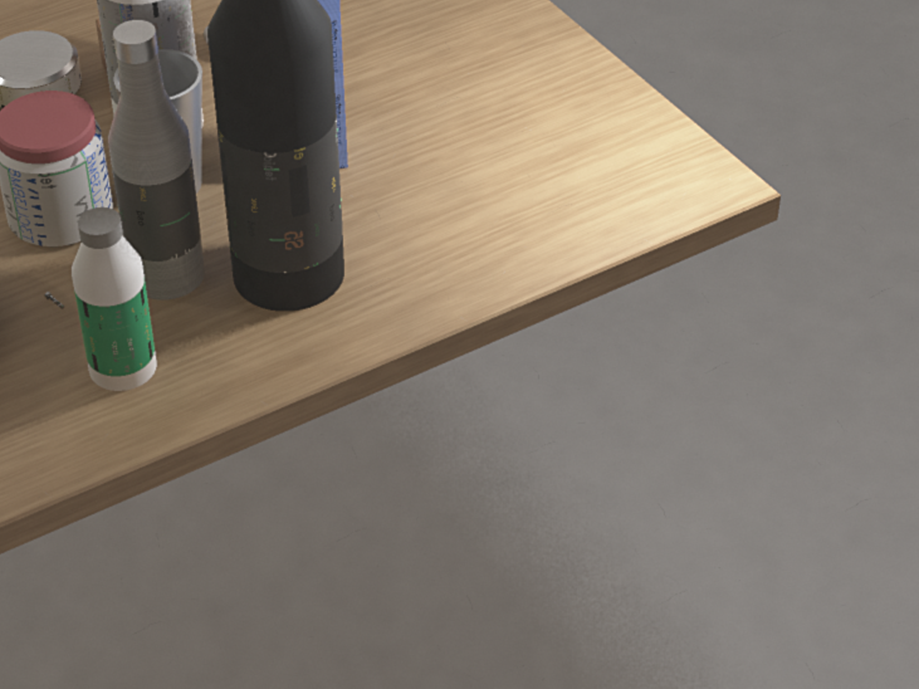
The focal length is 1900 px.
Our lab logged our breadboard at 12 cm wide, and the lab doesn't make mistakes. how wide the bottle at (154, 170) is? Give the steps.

Depth ≈ 140.0 cm
Edge pixels: (113, 165), (190, 154)
Size in the image = √((190 - 113)² + (165 - 154)²) = 78 px
Real size = depth × size in the image / focal length = 140.0 × 78 / 1900 = 5.7 cm
